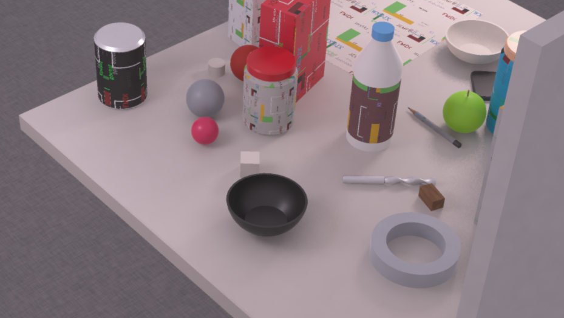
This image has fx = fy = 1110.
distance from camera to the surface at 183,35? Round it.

2.9 m

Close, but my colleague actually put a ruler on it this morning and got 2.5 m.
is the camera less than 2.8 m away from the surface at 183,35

yes

